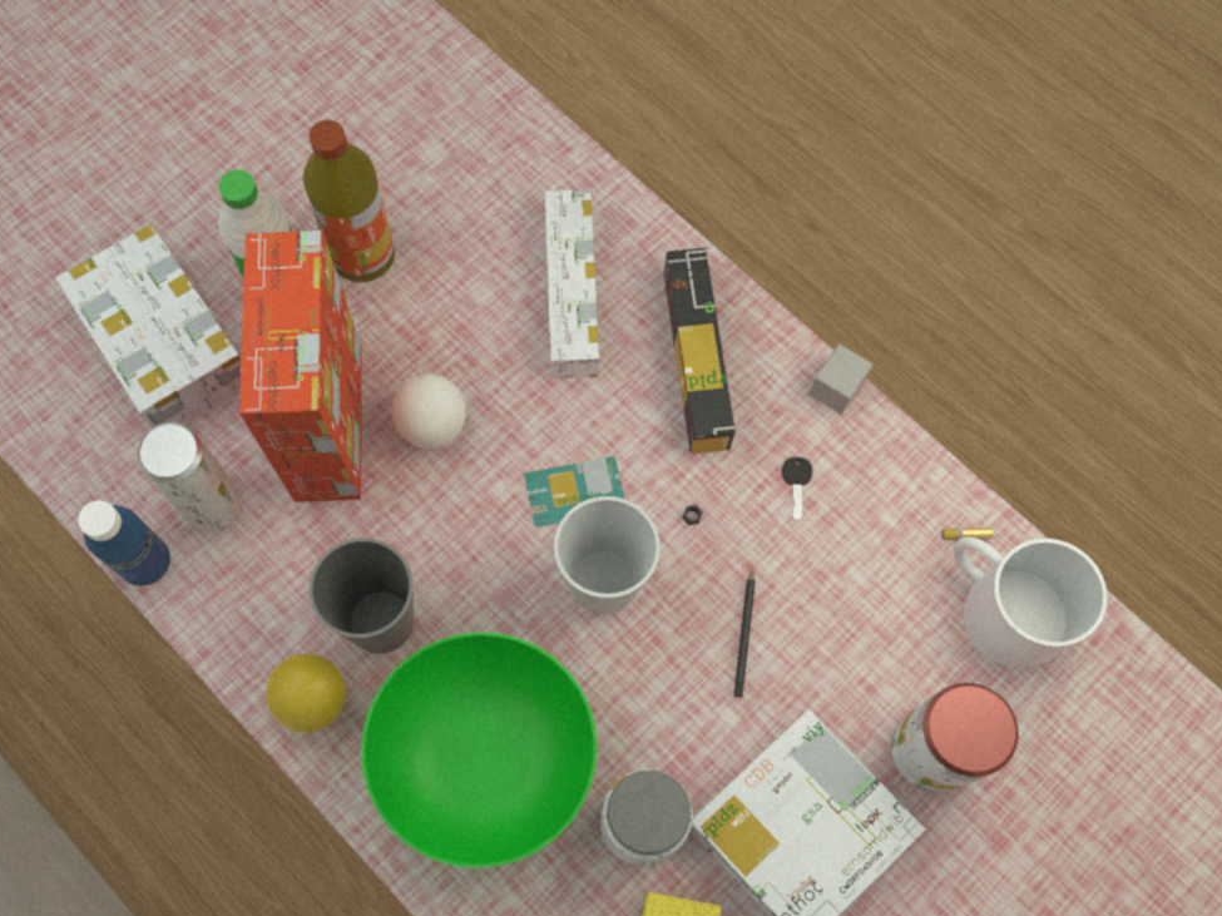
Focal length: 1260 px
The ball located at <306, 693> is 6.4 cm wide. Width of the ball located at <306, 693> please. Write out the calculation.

Actual span: about 6.4 cm (given)
There's nothing to calculate: the width is 6.4 cm.
